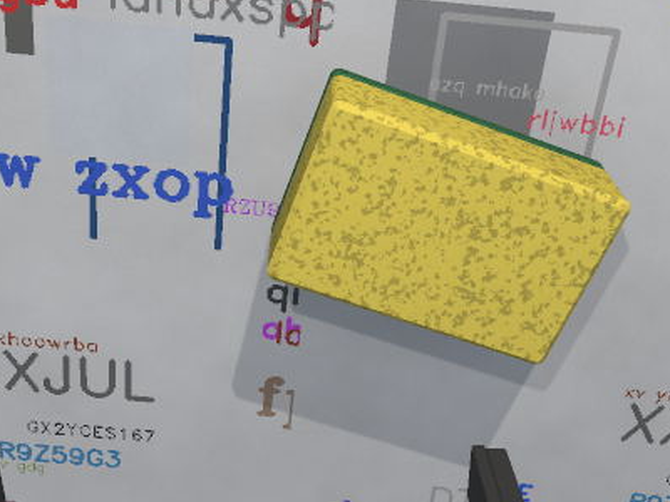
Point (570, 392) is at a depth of 32 centimeters.
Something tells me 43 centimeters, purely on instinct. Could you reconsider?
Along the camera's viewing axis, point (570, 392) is 32 centimeters out.
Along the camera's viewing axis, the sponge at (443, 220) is 25 centimeters out.
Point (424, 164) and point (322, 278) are 4 centimeters apart.
